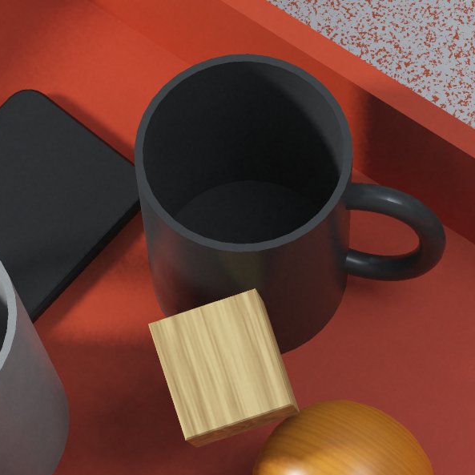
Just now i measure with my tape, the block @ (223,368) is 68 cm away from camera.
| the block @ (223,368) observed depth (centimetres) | 68 |
